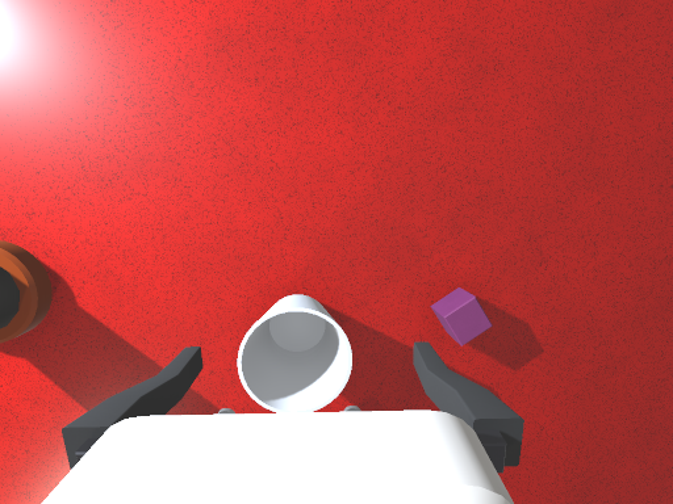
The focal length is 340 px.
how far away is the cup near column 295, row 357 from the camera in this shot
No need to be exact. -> approx. 0.33 meters
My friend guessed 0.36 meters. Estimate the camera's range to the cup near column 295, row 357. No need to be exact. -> approx. 0.33 meters
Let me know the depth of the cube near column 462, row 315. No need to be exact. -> approx. 0.31 meters
